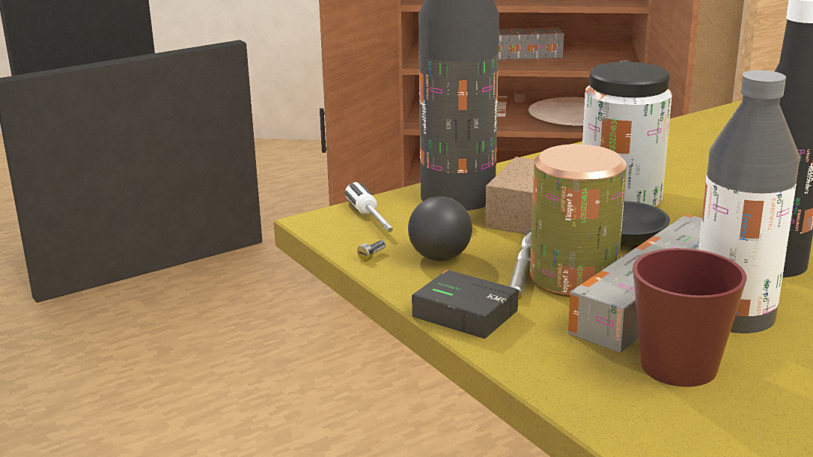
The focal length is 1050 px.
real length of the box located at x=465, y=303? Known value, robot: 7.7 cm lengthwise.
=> 7.7 cm
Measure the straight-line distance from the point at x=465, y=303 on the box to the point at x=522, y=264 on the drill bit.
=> 10 cm
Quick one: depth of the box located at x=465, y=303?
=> 81.6 cm
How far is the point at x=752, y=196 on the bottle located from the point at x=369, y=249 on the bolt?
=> 33.3 cm
